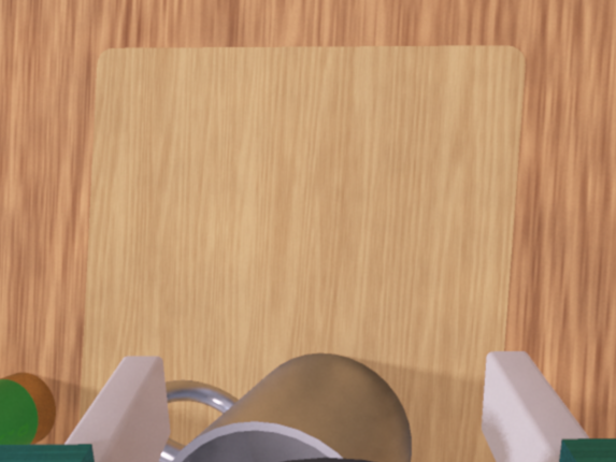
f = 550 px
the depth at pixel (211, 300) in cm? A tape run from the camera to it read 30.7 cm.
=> 30.7 cm
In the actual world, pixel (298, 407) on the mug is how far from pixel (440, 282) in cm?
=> ~10.5 cm
